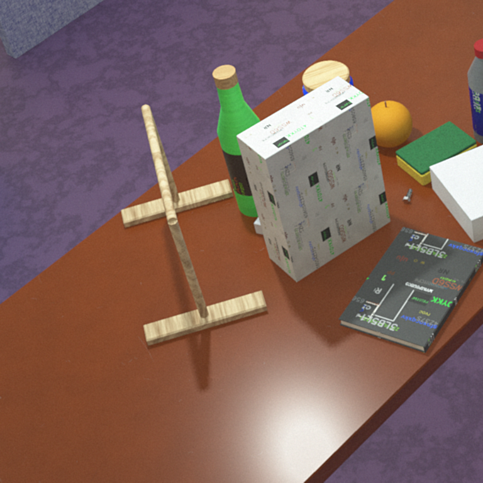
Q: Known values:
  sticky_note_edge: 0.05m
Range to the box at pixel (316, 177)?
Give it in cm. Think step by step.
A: Physical size ≈ 17.2 cm
Edge pixels: (252, 196), (379, 162)
Size in pixels = √((379 - 252)² + (196 - 162)²) = 131 px
Focal length ≈ 1260 px
Depth = focal length × physical size / size in pixels = 1260 × 17.2 / 131 = 165.4 cm
